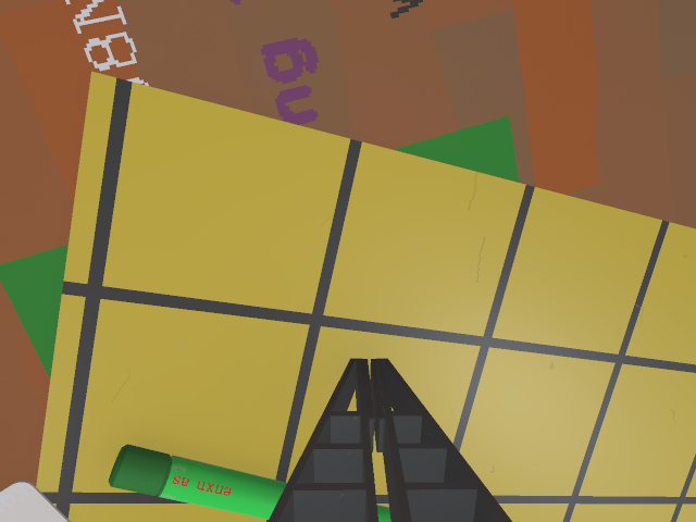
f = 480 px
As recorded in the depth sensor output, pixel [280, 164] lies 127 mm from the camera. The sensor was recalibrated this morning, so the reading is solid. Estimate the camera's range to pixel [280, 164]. The camera is separated from pixel [280, 164] by 127 mm.
